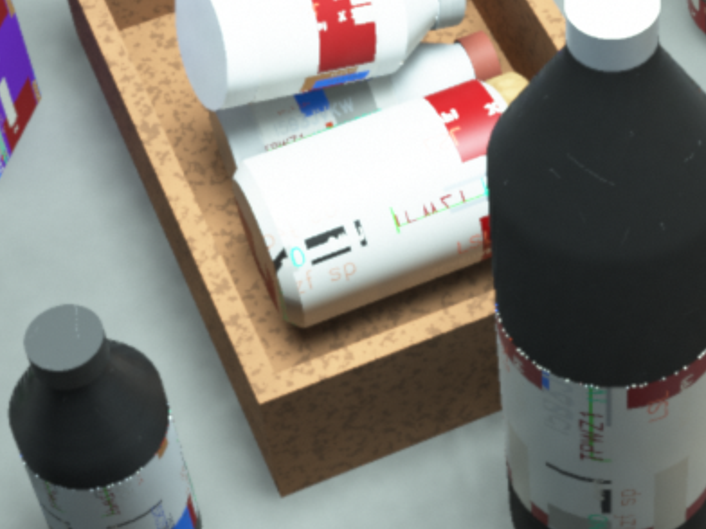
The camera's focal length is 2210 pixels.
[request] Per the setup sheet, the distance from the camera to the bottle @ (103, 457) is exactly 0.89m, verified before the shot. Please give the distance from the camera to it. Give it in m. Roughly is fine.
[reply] 0.89m
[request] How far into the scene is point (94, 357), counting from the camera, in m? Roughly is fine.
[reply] 0.87m
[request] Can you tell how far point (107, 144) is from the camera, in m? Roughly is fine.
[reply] 1.13m
